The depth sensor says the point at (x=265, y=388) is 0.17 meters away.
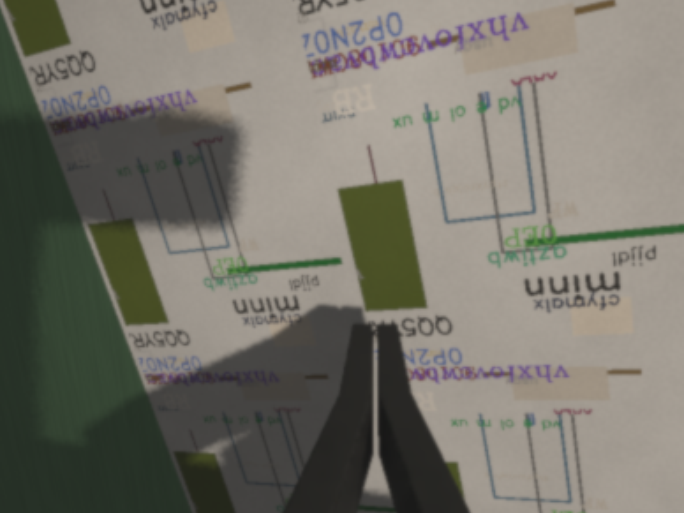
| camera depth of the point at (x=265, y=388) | 0.17 meters. |
